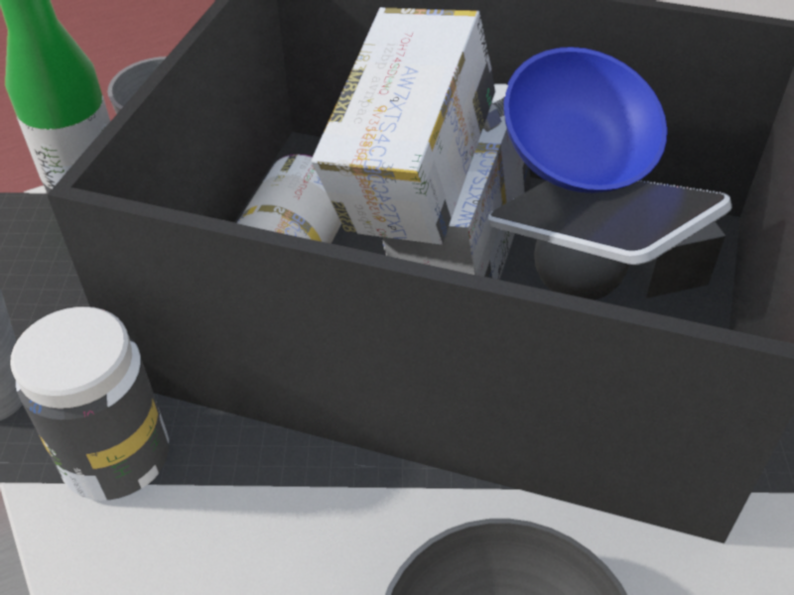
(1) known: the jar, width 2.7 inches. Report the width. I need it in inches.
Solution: 2.7 inches
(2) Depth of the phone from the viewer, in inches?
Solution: About 22.3 inches
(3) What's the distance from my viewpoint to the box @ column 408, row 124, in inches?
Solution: About 22 inches
